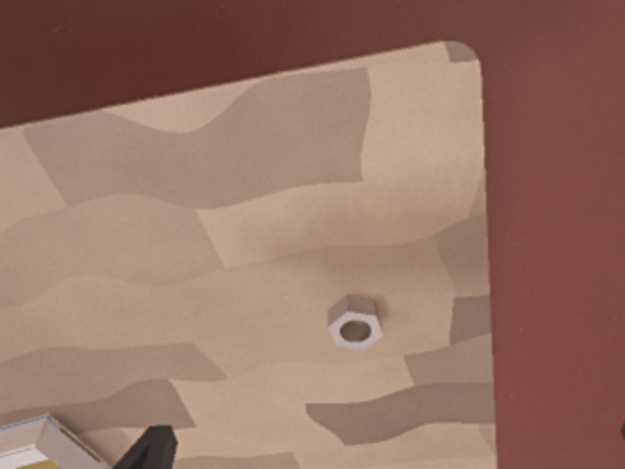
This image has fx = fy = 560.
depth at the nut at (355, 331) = 18.7 centimetres
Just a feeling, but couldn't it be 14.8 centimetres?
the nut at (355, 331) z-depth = 18.7 centimetres
